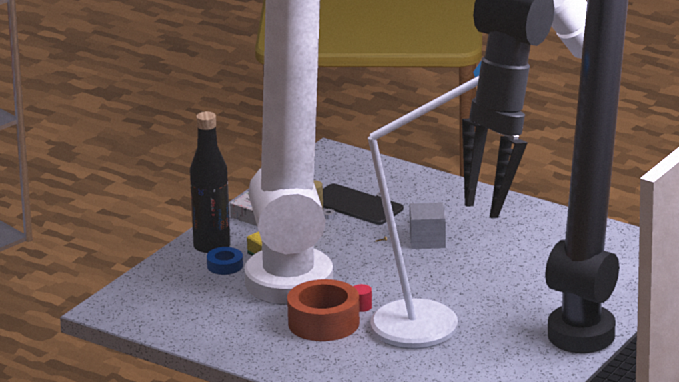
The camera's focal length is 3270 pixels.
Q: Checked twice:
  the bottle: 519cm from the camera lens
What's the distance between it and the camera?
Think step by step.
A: Distance from the camera = 519.0 cm (as stated)
There's nothing to calculate: the depth is 519.0 cm.
